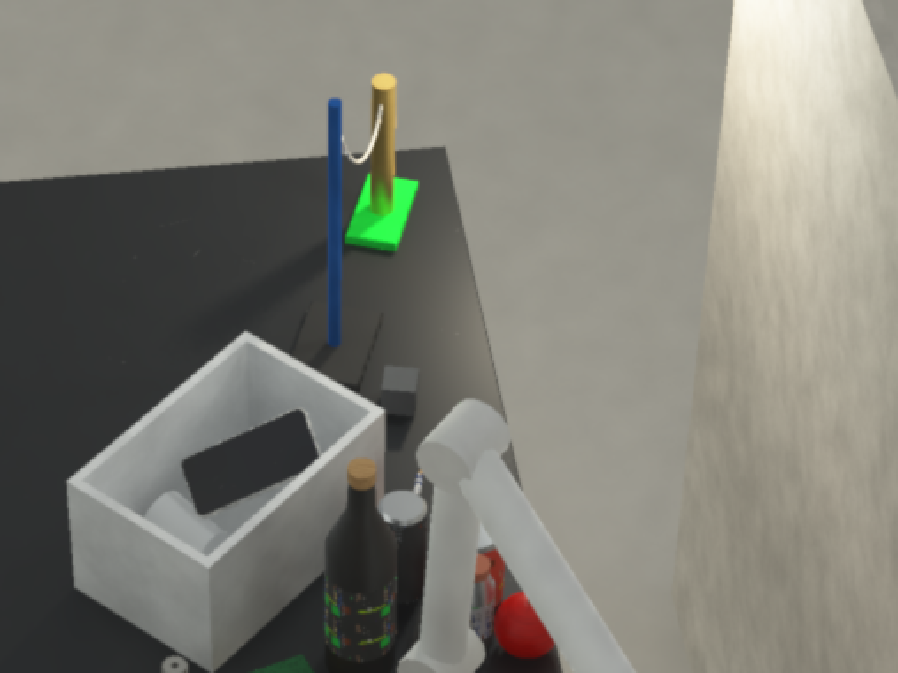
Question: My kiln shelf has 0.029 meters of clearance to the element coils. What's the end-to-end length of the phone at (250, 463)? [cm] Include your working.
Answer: Distance from the camera ≈ 384.1 cm
Edge pixels: (188, 491), (314, 435)
Apparent span = √((314 - 188)² + (491 - 435)²) = 138 px
Focal length ≈ 3480 px
True span = distance from the camera × apparent span / focal length = 384.1 × 138 / 3480 = 15.2 cm
